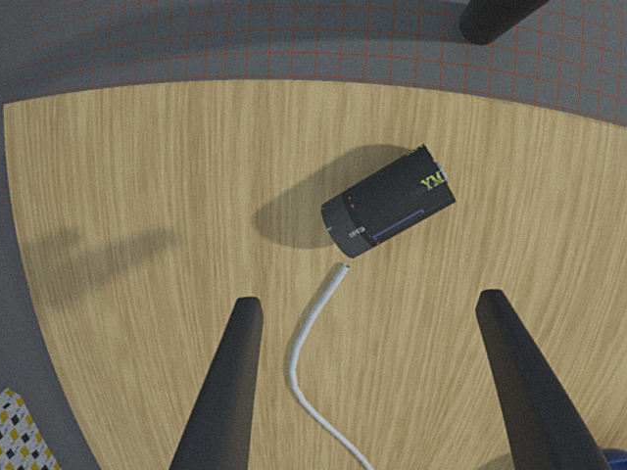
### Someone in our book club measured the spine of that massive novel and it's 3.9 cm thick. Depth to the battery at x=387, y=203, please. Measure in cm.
I'd estimate 17.1 cm.

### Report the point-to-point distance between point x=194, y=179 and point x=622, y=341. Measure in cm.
About 31 cm apart.

